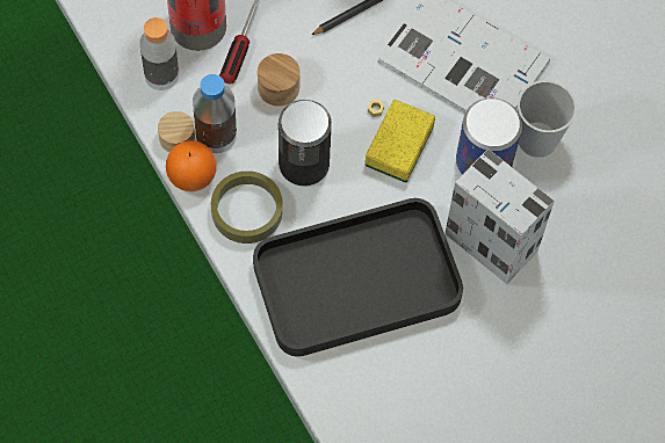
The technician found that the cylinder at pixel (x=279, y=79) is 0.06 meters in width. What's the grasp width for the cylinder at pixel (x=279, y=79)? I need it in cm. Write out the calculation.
Real size ≈ 6.0 cm (your figure)
No estimate is needed, so the answer is 6.0 cm.
